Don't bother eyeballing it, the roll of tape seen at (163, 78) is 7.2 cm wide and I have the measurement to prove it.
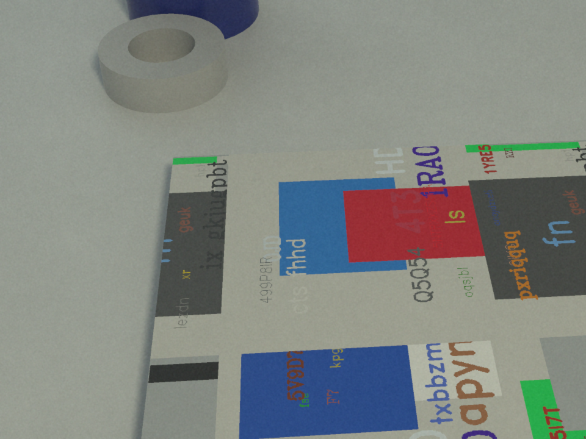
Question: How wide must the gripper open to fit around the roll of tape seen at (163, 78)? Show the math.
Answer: Physical size ≈ 7.2 cm (as stated)
So the width is 7.2 cm.
